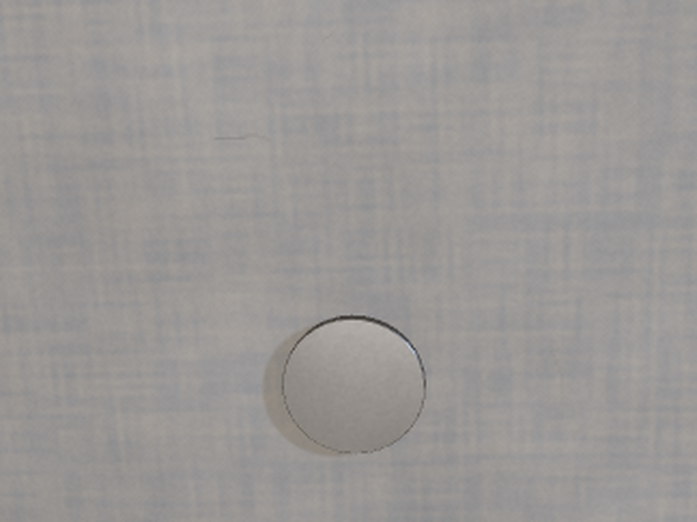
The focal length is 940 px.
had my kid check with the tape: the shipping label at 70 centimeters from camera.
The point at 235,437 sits 15 centimeters from the camera.
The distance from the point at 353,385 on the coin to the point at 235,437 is 2 centimeters.
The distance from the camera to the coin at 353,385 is 14 centimeters.
